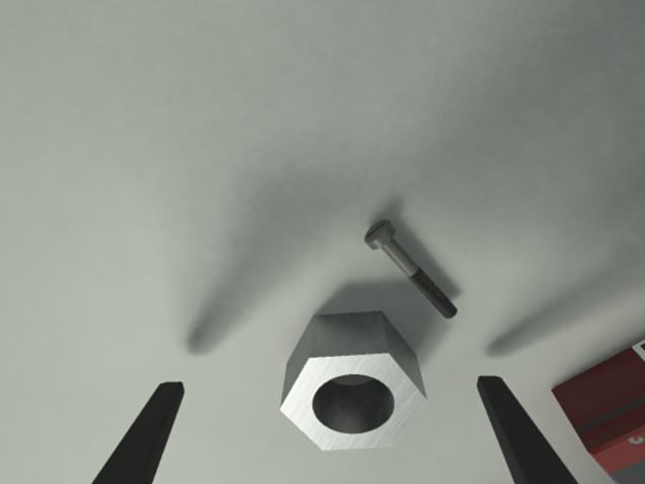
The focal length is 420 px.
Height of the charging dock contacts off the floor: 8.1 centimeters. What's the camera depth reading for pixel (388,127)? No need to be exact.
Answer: ~9 centimeters.
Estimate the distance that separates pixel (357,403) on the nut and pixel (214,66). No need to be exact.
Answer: ~9 centimeters.
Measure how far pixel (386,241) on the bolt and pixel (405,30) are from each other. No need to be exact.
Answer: ~4 centimeters.
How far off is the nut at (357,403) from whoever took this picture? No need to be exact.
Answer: ~12 centimeters.
